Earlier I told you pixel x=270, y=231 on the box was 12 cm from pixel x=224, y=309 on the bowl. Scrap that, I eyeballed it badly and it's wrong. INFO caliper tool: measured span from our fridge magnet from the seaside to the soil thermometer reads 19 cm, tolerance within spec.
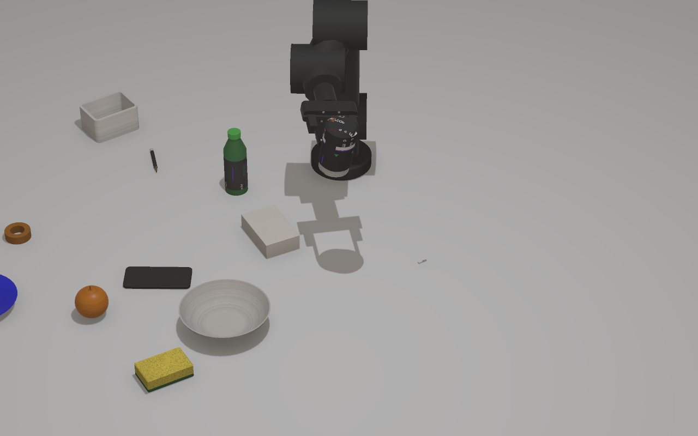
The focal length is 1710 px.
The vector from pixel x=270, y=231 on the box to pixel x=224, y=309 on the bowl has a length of 25 cm.
